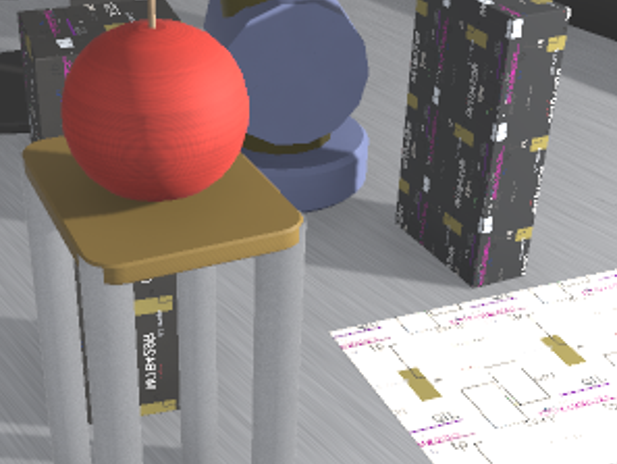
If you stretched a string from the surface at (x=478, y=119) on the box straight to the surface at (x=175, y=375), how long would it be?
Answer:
approx. 234mm
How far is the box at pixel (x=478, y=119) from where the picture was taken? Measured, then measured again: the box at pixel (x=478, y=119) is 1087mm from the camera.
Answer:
1087mm
